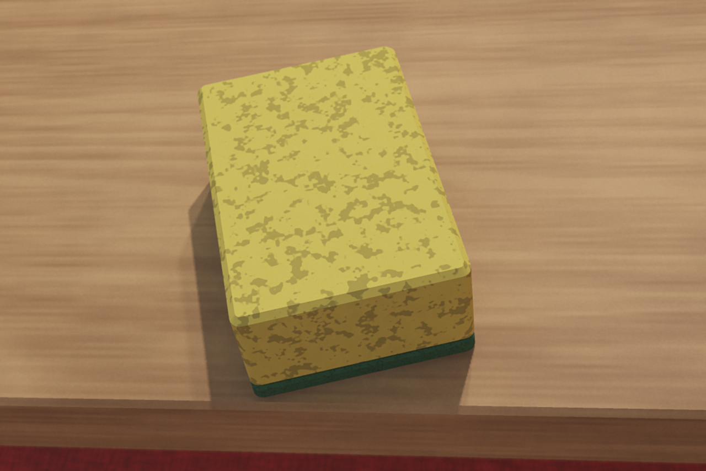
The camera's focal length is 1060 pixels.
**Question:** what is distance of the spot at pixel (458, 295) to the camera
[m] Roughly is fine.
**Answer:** 0.31

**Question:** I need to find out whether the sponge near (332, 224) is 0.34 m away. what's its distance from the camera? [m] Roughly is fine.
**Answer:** 0.33

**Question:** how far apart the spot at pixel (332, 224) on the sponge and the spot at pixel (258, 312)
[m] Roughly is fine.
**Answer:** 0.04

